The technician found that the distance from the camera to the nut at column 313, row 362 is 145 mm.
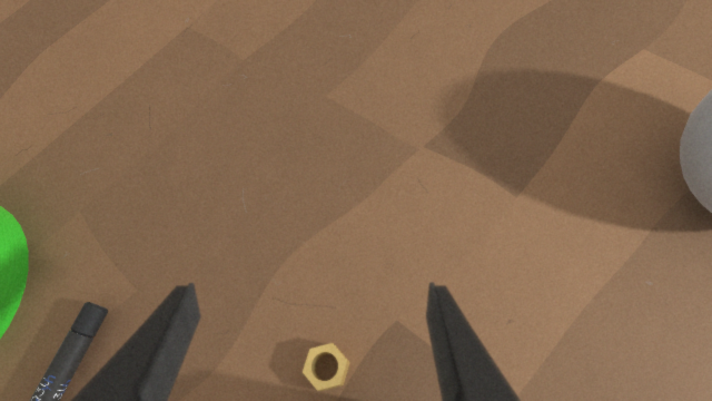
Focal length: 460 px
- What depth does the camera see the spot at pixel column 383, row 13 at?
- 206 mm
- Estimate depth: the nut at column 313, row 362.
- 145 mm
